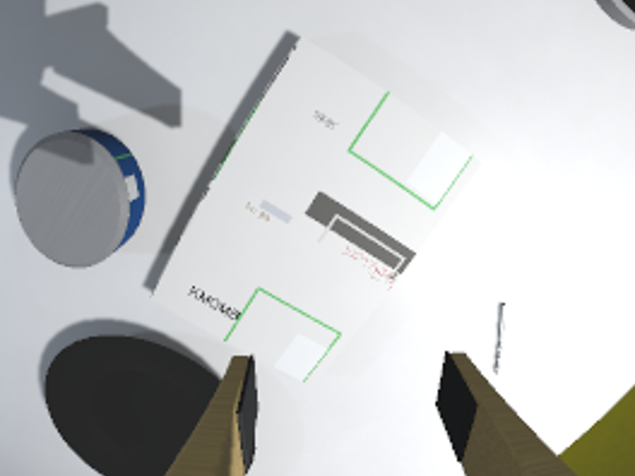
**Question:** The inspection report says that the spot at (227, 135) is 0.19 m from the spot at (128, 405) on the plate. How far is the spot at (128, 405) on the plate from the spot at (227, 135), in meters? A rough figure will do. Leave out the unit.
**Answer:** 0.19

